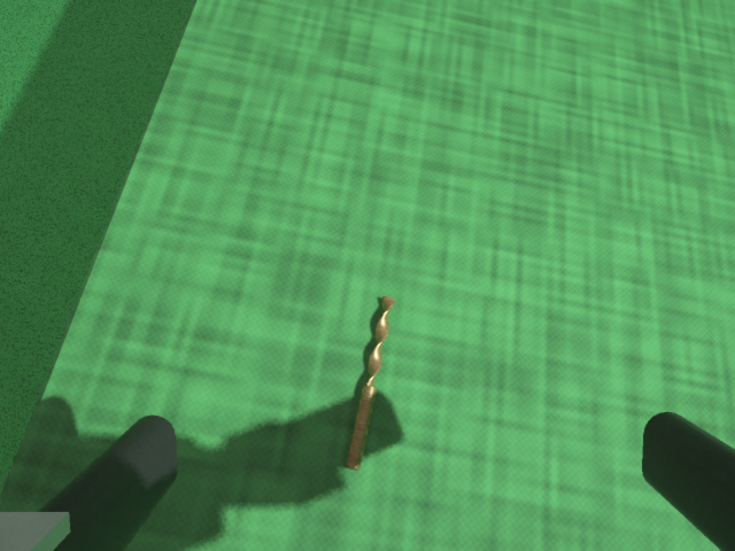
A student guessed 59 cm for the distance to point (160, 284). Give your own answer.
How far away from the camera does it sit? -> 20 cm.
